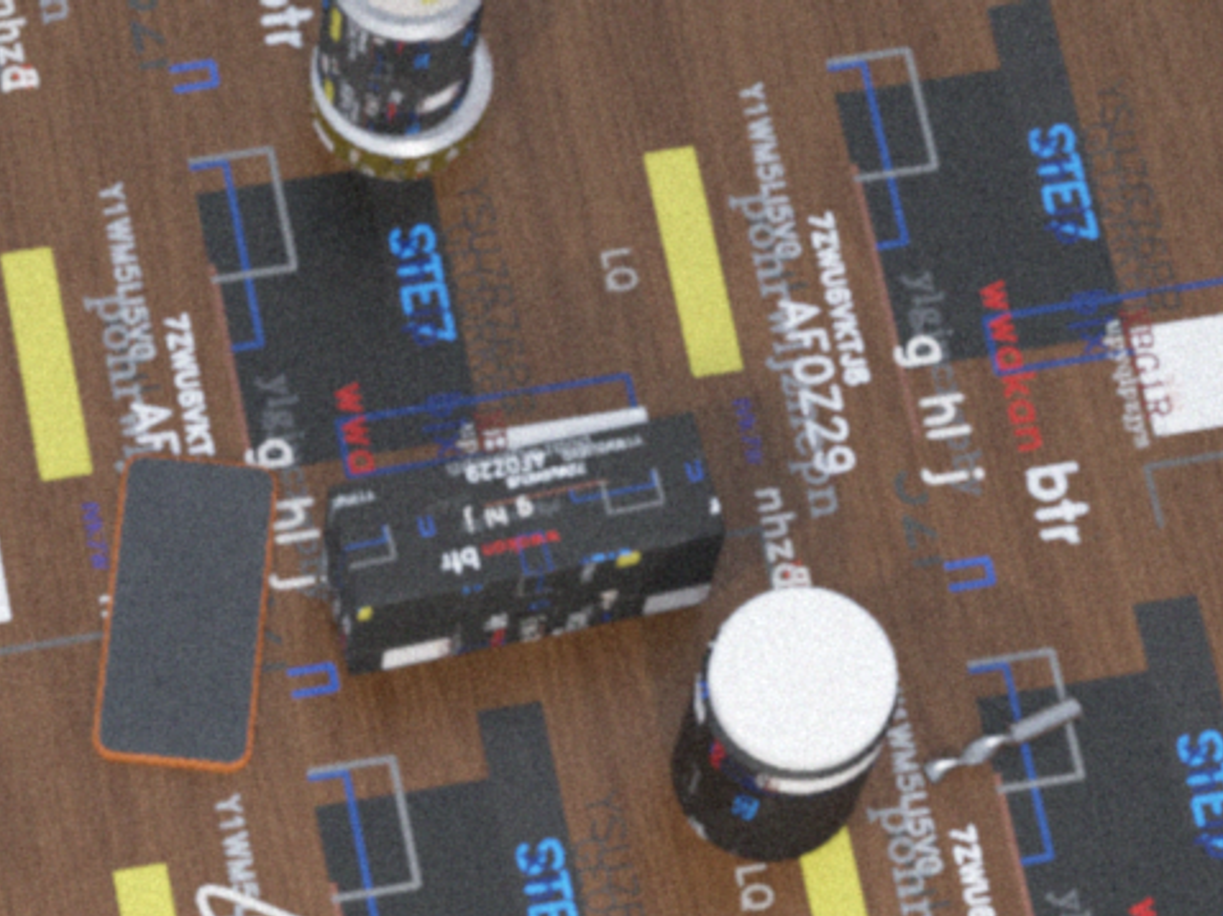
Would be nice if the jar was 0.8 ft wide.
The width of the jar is 0.3 ft.
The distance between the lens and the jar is 7.7 ft.
